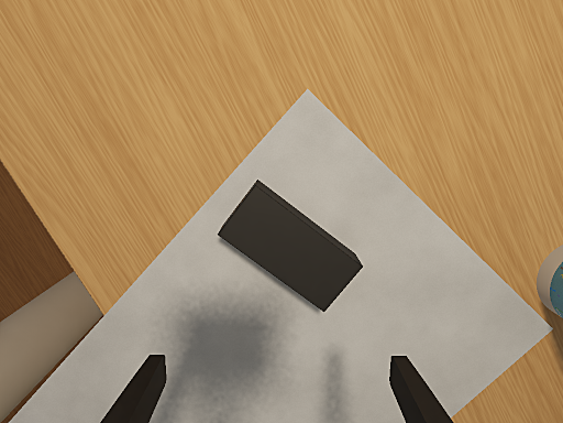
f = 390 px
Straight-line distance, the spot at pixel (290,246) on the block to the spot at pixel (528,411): 0.249 m.
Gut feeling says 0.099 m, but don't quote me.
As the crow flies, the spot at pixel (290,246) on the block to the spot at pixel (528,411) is 0.249 m.
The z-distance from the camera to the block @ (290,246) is 0.255 m.
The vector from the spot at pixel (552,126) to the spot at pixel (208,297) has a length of 0.275 m.
